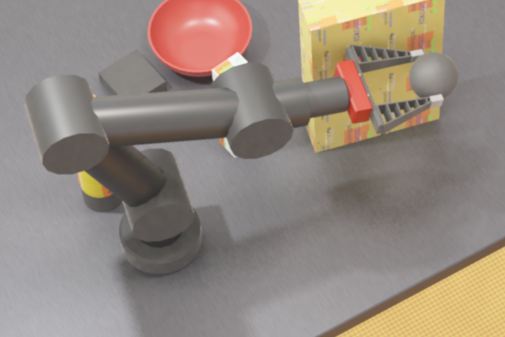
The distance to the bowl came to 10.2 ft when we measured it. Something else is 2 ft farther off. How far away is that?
12.2 ft

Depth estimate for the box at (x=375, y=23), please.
9.1 ft

